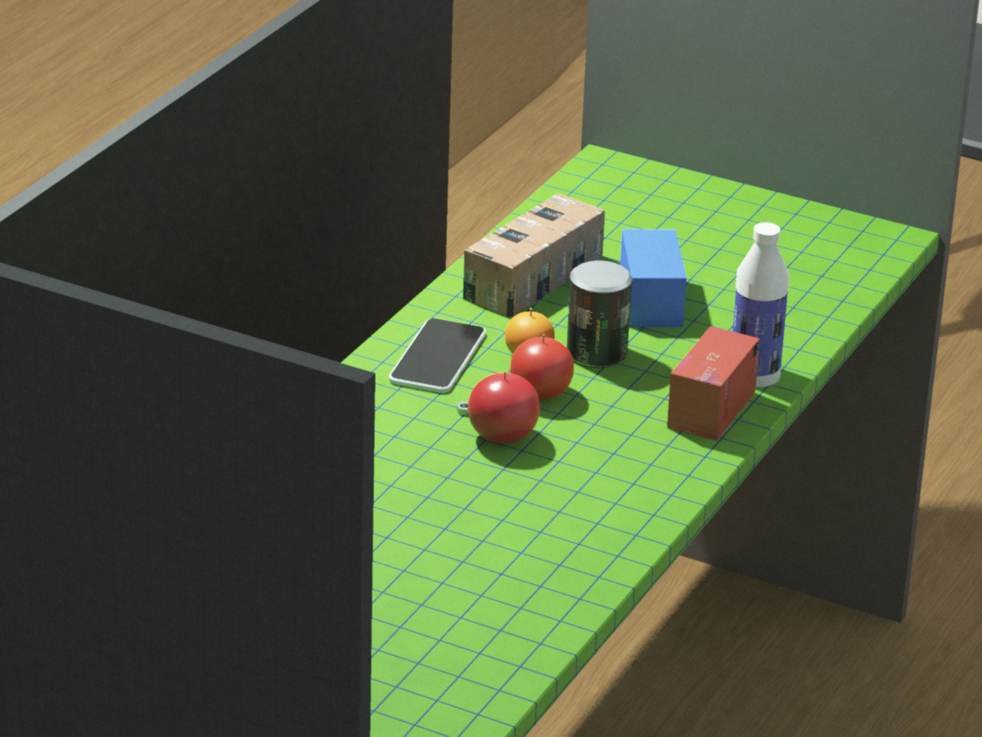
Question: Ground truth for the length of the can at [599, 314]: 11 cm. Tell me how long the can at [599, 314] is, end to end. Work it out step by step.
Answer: Real size = 11.0 cm (your figure)
So the length is 11.0 cm.
